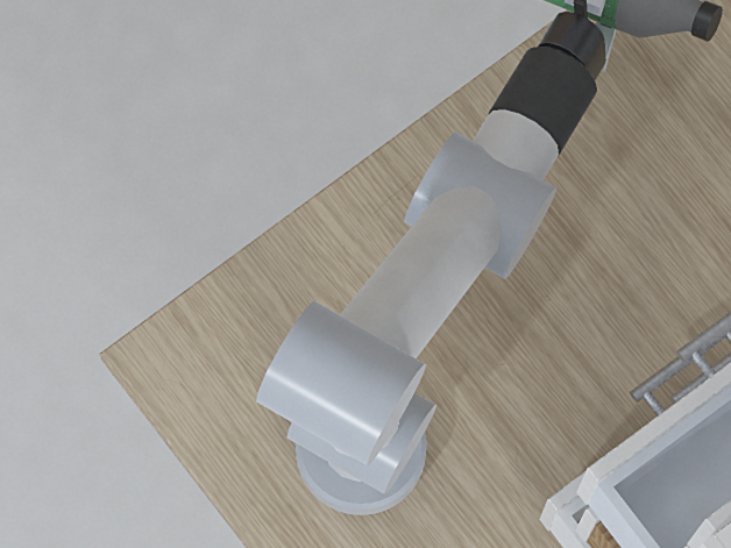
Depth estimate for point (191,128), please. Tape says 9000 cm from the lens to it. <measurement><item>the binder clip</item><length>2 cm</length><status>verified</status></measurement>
I think there's been a mix-up: it looks like 320 cm, not 9000 cm.
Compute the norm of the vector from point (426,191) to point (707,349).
Around 31 cm.
